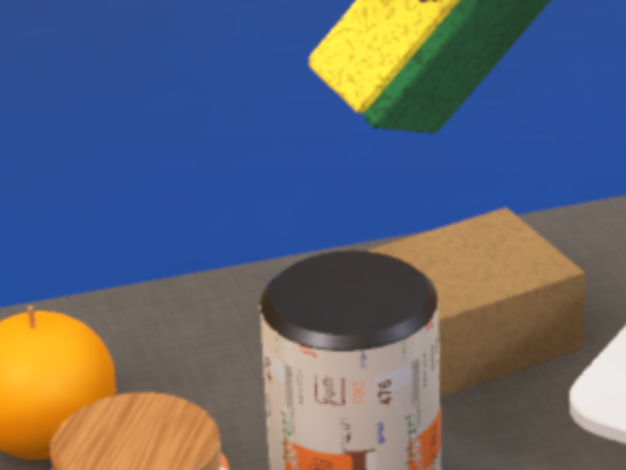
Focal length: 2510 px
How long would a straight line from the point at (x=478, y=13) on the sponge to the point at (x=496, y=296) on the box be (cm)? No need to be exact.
41 centimeters.
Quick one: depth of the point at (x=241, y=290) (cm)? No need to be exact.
126 centimeters.
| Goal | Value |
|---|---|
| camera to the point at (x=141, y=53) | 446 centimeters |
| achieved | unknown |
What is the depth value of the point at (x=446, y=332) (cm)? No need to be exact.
115 centimeters.
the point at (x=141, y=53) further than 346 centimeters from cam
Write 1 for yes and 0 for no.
0
